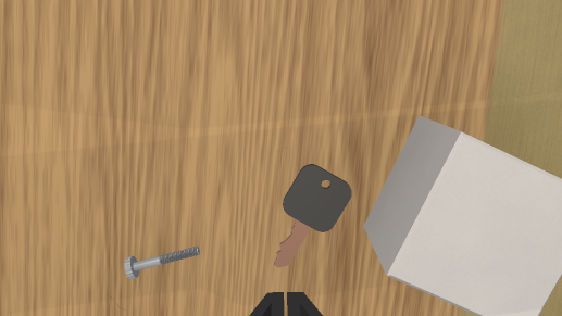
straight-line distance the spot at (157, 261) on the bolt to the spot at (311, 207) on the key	2.7 inches
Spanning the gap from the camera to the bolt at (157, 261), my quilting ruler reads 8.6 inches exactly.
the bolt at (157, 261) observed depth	8.6 inches
